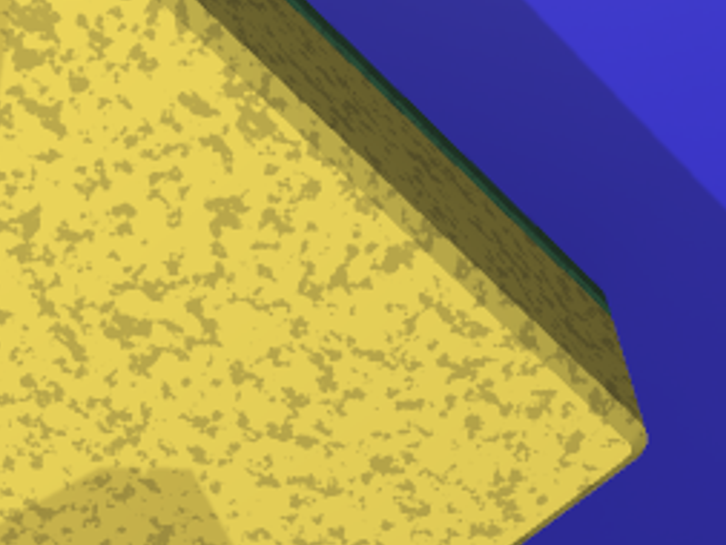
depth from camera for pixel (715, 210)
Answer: 0.212 m
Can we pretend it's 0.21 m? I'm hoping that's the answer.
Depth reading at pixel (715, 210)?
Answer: 0.212 m
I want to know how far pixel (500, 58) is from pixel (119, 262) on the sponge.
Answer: 0.055 m
